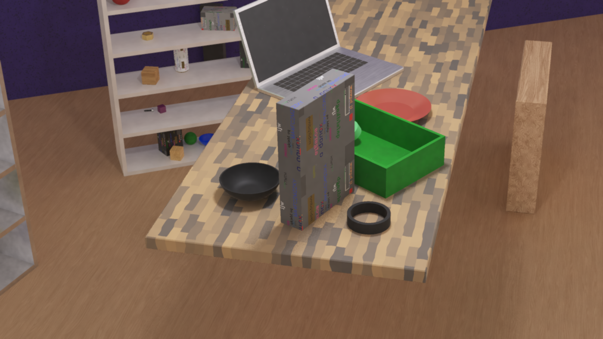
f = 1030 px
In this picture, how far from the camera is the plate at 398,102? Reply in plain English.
Looks like 2.61 m.
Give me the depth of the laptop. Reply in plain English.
Estimated at 2.8 m.
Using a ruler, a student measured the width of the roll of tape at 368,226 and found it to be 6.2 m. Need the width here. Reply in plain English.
I think there's been a mix-up: it looks like 0.09 m, not 6.2 m.
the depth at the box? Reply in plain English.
The depth is 2.07 m.
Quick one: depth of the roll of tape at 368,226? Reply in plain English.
Somewhere near 2.09 m.
